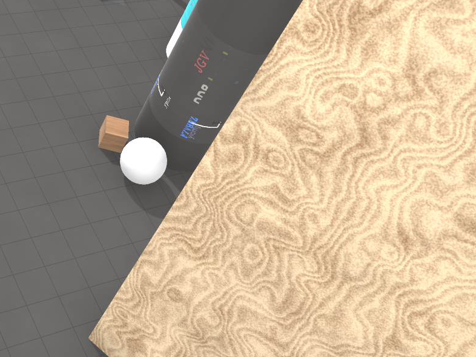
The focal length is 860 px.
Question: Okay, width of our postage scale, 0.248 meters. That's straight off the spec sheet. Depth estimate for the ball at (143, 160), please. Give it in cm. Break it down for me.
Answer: True size ≈ 3.9 cm
Edge pixels: (120, 161), (166, 161)
Size in the image = 166 - 120 = 46 px
Depth = focal length × true size / size in the image = 860 × 3.9 / 46 = 72.9 cm
